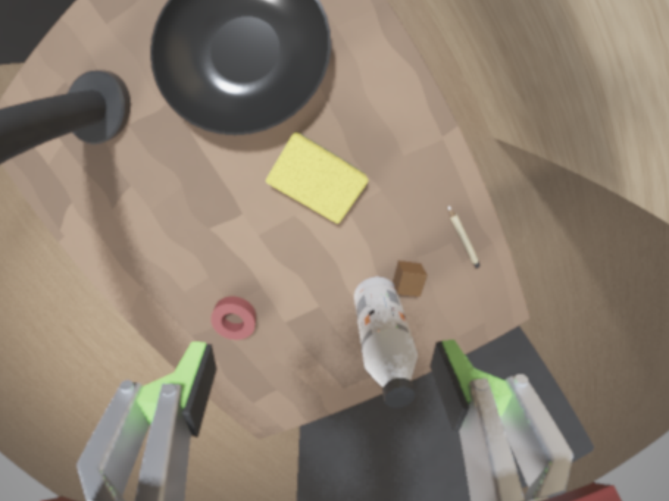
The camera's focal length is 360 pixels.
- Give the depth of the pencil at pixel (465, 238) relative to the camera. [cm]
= 43.7
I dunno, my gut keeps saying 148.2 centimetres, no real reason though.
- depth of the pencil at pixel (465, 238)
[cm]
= 43.7
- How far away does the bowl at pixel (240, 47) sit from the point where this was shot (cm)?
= 33
